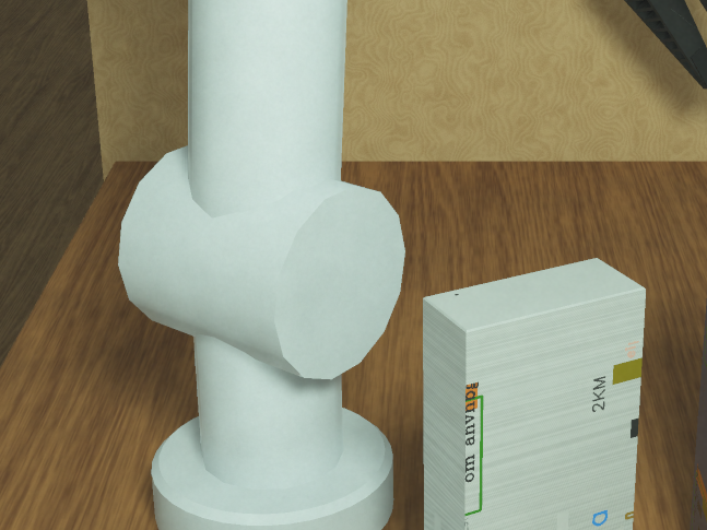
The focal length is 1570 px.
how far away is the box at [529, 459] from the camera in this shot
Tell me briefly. About 0.675 meters from the camera.
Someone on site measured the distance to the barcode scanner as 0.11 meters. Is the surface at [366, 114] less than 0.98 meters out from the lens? No
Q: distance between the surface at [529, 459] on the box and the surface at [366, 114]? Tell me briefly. Just about 0.671 meters.
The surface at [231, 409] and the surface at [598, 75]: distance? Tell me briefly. ~0.615 meters
